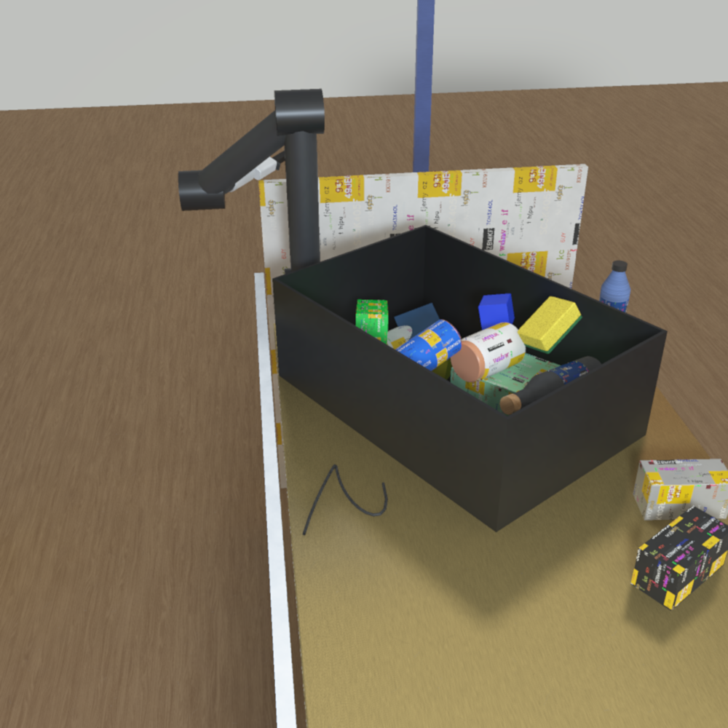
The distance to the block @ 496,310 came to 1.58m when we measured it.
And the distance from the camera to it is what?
That's 1.58m.
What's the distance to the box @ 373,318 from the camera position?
The depth is 1.59m.
